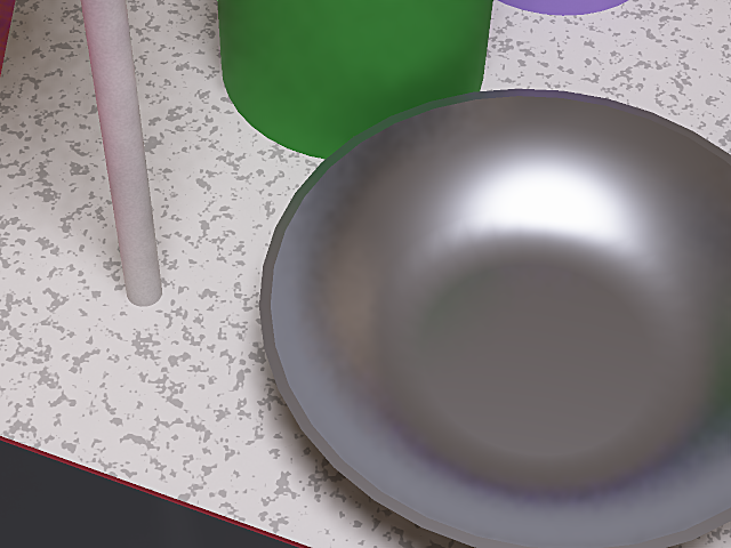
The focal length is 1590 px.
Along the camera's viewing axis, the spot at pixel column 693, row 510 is 39.8 centimeters out.
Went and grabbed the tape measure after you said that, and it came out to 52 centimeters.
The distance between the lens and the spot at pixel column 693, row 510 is 52 centimeters.
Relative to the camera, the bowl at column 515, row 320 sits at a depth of 59.1 centimeters.
